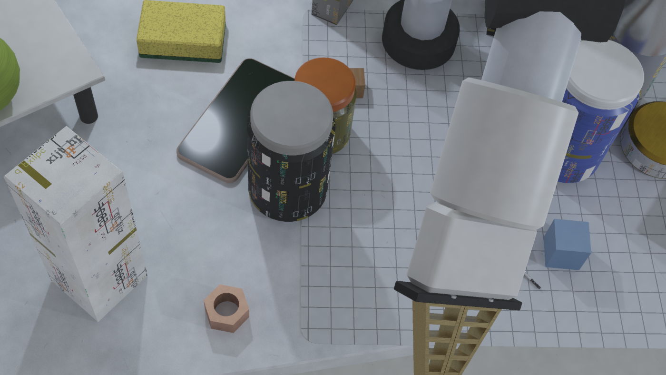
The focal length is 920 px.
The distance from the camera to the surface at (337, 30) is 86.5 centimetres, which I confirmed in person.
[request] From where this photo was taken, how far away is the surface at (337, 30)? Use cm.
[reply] 86.5 centimetres
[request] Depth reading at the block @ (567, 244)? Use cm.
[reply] about 72.9 centimetres
